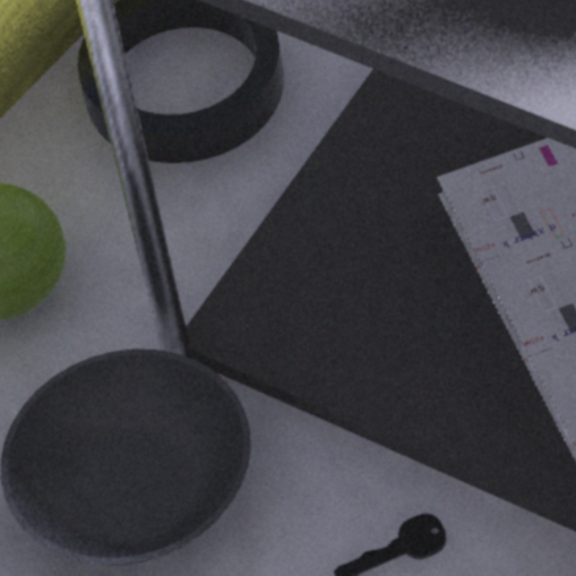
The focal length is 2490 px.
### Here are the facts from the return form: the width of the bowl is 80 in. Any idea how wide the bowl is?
It looks closer to 4.2 in, so I'd double-check that 80 in.

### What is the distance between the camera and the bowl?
around 43.3 in

